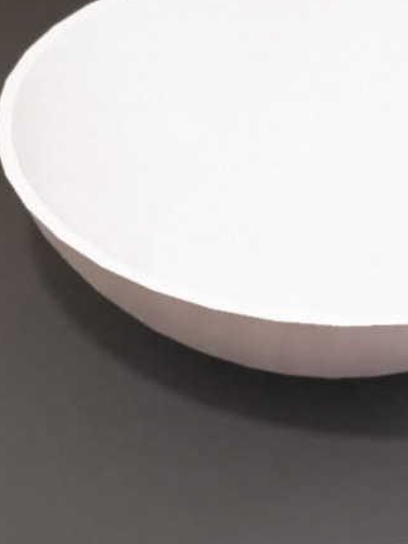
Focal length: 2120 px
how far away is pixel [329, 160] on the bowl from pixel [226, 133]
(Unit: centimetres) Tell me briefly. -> They're about 2.4 cm apart.
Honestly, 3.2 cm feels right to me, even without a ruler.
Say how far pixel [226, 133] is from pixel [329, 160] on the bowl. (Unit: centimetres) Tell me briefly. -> Estimated: 2.4 cm.
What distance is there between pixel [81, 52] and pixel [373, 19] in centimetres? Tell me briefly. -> I get 7.1 cm.
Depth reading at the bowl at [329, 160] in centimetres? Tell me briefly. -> It's 48.8 cm away.
